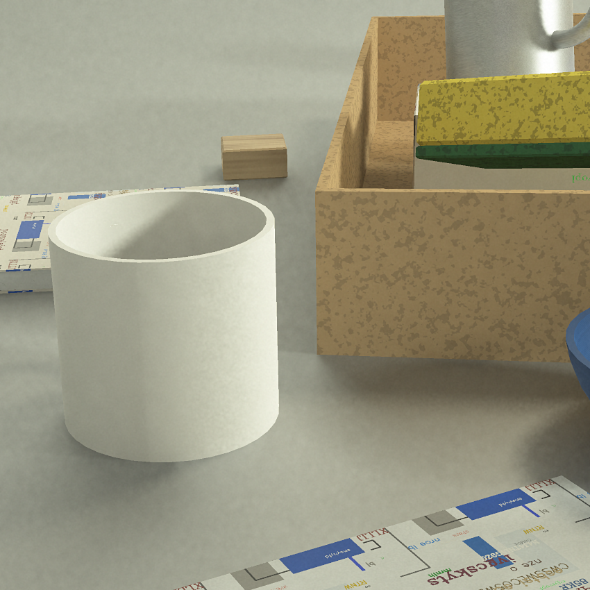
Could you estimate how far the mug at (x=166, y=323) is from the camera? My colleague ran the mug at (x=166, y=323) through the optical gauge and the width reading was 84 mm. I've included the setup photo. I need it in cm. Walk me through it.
True size = 8.4 cm (your figure)
Edges: (56, 328), (276, 323)
Size in the image = sqrt((276 - 56)**2 + (328 - 323)**2) = 220 px
Focal length ~ 1350 px
Distance from the camera = focal length * true size / size in the image = 1350 * 8.4 / 220 = 51.5 cm
